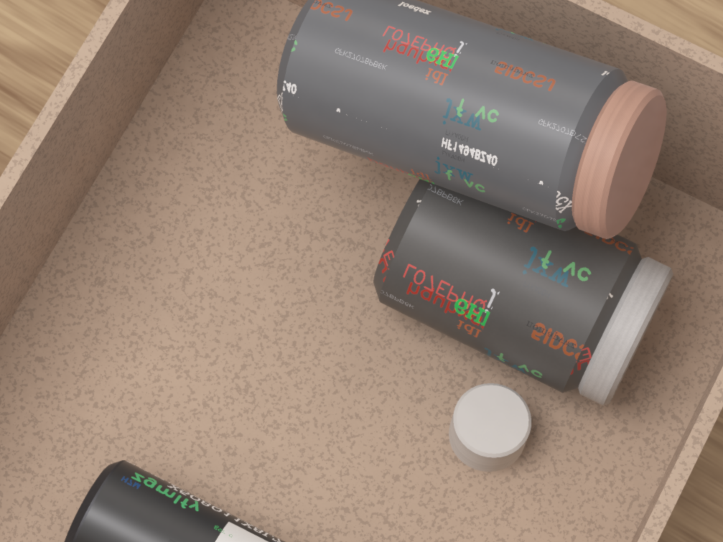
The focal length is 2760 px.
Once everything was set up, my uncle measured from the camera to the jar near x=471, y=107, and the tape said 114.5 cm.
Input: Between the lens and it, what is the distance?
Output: 114.5 cm
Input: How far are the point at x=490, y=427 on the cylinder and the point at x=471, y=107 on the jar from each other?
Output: ~15.4 cm
